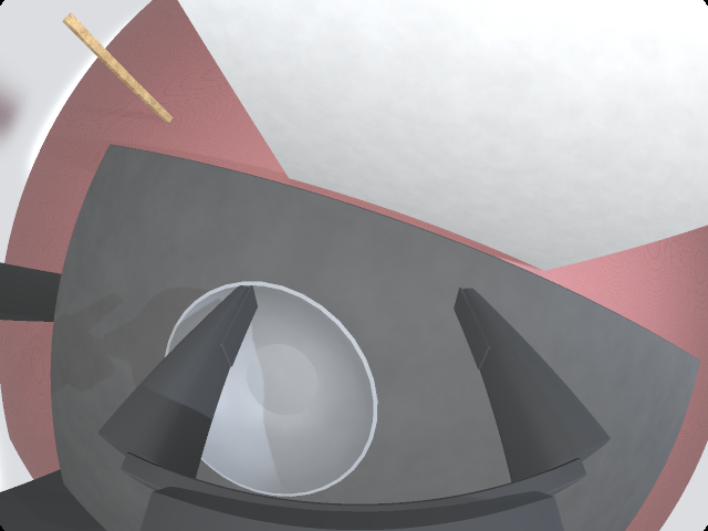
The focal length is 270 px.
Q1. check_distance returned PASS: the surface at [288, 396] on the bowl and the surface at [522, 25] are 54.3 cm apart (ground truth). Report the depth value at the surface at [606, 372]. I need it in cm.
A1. 22.5

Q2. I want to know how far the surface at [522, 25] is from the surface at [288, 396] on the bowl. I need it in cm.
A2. 54.3

